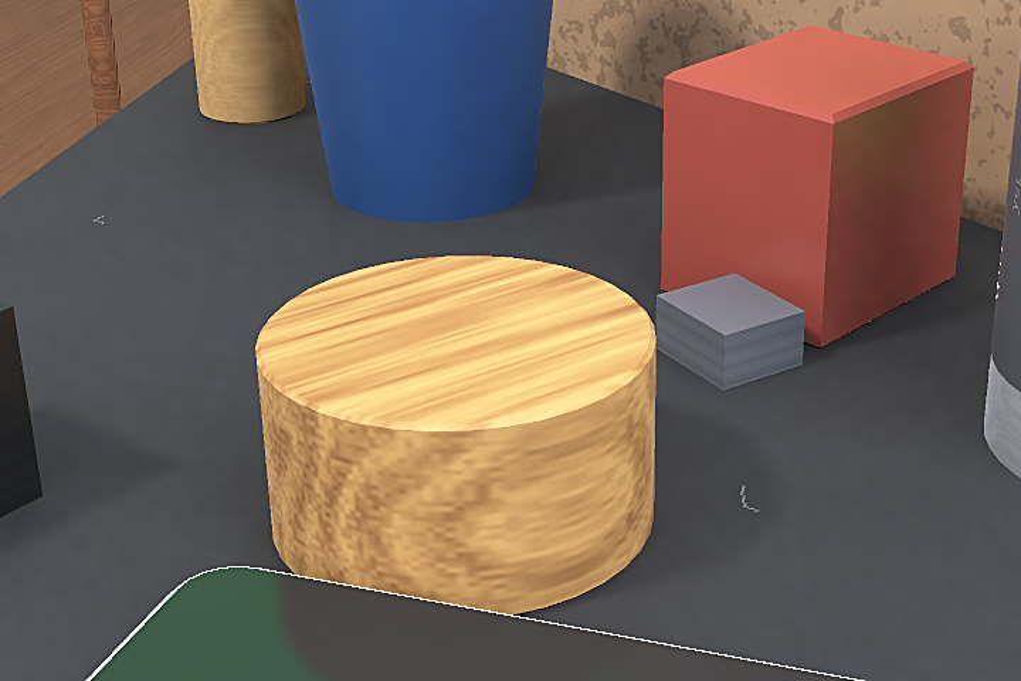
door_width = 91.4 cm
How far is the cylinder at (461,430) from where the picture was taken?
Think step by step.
Actual size ≈ 5.8 cm
Endpoints: (264, 432), (654, 437)
Size in pixels = sqrt((654 - 264)^2 + (437 - 432)^2) = 390 px
Focal length ≈ 1800 px
Depth = focal length * actual size / size in pixels = 1800 * 5.8 / 390 = 26.8 cm
